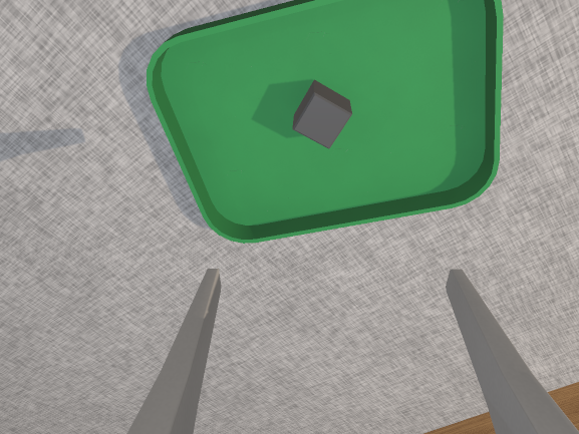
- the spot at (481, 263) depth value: 32 centimeters
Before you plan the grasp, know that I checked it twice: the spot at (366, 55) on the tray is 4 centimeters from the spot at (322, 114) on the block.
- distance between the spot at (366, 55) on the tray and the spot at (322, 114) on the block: 4 centimeters
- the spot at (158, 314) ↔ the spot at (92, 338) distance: 7 centimeters
